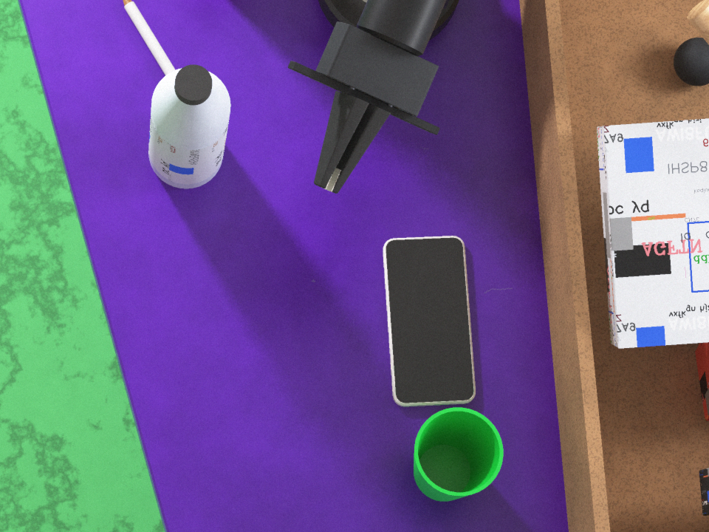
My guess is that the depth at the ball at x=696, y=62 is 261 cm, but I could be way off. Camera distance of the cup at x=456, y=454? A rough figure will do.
It's 231 cm away.
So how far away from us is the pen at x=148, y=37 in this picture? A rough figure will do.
The depth is 237 cm.
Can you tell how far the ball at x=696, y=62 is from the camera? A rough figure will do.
237 cm from the camera.
